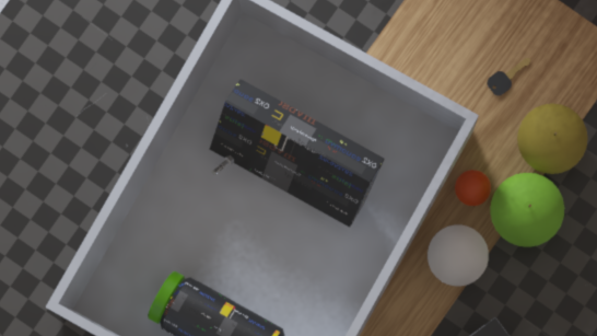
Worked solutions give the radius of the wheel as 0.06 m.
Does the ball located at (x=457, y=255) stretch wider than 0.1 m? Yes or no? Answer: no
